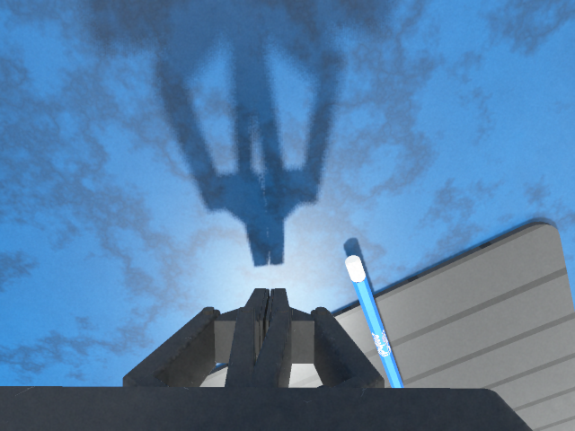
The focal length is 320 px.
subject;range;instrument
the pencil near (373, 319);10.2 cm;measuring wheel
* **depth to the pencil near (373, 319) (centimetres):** 10.2
